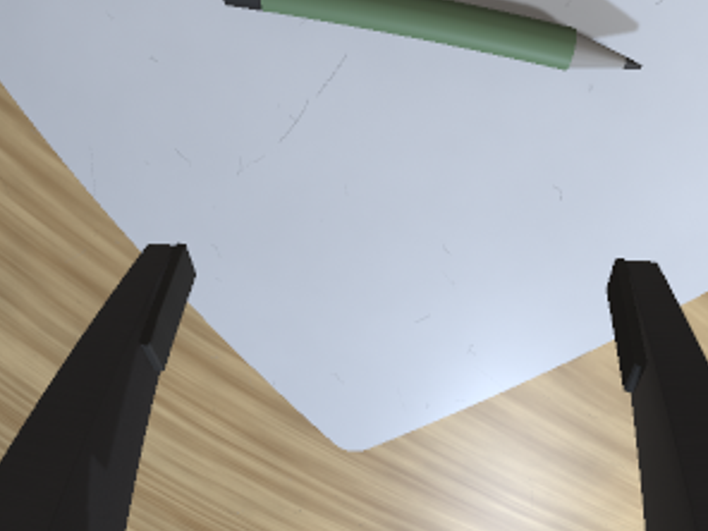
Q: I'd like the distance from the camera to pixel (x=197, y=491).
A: 15.1 inches
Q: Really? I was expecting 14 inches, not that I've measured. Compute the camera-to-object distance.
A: 15.1 inches
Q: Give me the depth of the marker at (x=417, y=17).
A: 7.8 inches
